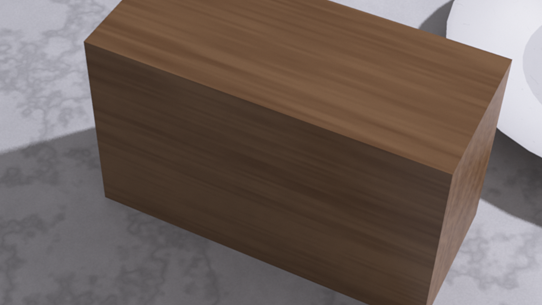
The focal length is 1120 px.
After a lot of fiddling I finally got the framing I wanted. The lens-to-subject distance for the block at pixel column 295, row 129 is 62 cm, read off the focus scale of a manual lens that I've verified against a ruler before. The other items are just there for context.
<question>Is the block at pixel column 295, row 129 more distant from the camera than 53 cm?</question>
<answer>yes</answer>
